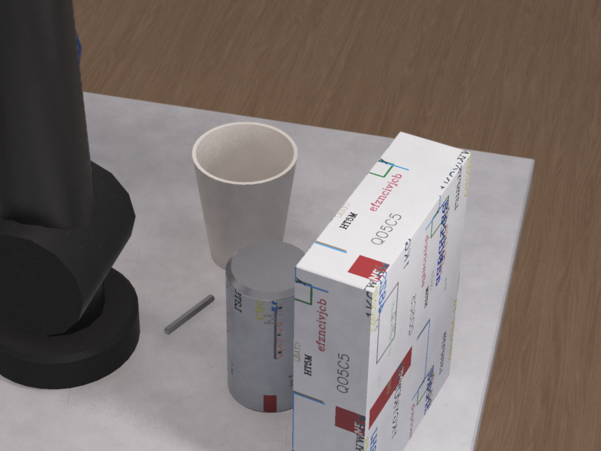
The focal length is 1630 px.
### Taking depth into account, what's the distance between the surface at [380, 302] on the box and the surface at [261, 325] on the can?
158 mm.

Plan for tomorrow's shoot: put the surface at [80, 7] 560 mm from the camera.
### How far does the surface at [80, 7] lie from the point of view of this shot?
3086 mm.

